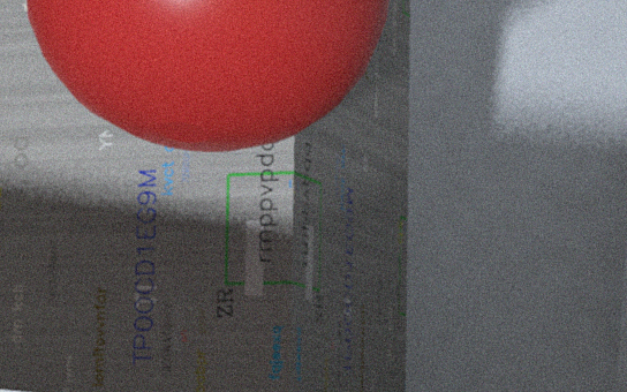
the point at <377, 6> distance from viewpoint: 396 mm.
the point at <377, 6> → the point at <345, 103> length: 66 mm.
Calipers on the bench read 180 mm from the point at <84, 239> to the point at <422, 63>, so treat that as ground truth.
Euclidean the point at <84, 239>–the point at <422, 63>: 180 mm.
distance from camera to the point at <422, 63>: 602 mm.
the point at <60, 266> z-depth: 444 mm.
